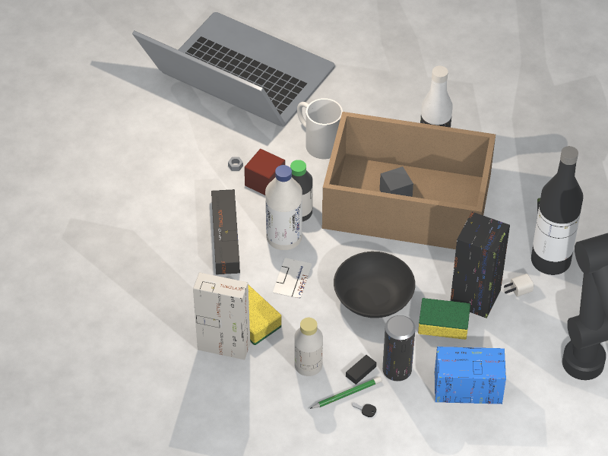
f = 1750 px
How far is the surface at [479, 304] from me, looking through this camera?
approximately 3.21 m
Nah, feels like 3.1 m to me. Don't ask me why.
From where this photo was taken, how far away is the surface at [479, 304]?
approximately 3.21 m
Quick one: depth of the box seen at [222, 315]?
approximately 3.09 m
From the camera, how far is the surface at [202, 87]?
approximately 3.58 m
